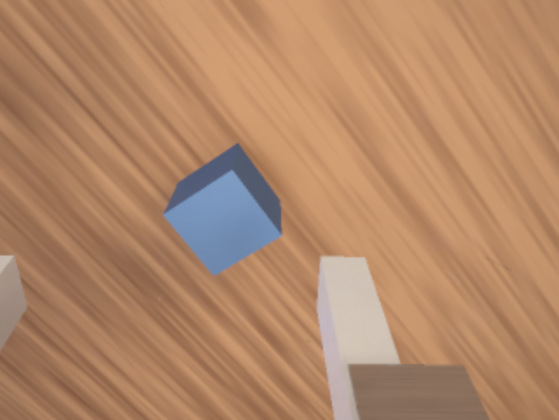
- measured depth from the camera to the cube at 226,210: 180 mm.
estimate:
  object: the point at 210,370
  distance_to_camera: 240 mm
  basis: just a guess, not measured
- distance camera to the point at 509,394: 261 mm.
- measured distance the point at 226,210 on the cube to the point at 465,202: 105 mm.
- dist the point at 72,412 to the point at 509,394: 225 mm.
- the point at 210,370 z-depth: 253 mm.
